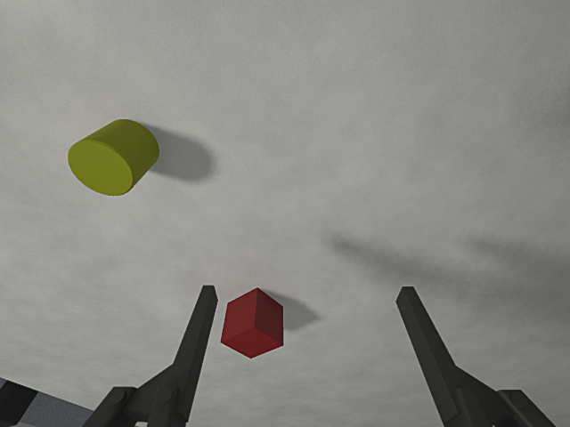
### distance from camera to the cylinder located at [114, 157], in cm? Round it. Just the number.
12

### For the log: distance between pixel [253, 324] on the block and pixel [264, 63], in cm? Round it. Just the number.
18

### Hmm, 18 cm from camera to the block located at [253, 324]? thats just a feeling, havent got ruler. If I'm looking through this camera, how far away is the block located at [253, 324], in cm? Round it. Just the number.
20

